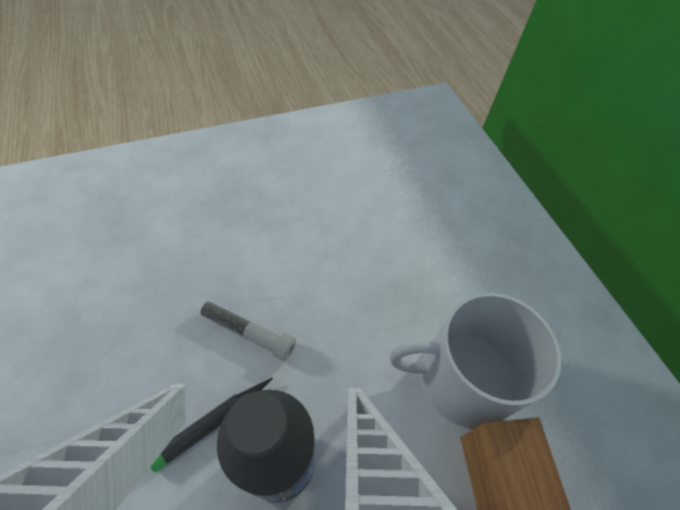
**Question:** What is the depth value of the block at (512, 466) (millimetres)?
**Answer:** 306 mm

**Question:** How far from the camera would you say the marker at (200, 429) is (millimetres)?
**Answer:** 354 mm

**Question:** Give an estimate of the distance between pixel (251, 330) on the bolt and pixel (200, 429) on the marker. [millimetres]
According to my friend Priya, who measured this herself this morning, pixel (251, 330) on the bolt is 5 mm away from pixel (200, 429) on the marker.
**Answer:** About 94 mm, going by the photo. Is 5 mm a typo?

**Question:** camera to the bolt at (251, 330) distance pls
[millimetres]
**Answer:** 399 mm

